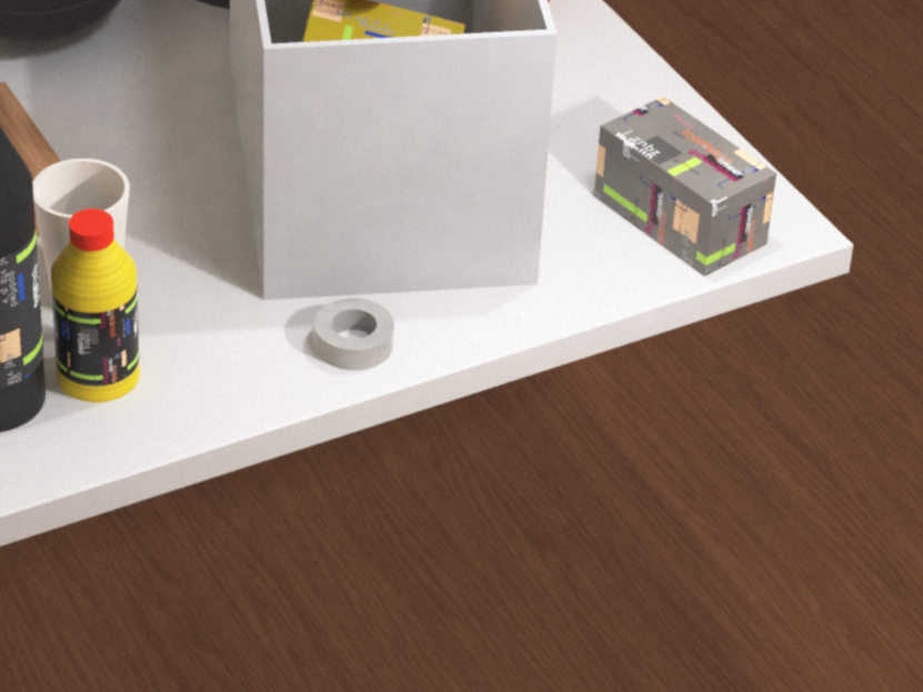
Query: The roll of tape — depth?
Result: About 6.6 feet
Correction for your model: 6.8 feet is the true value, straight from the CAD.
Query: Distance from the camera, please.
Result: 6.8 feet
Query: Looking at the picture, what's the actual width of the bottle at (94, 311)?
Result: About 0.2 feet
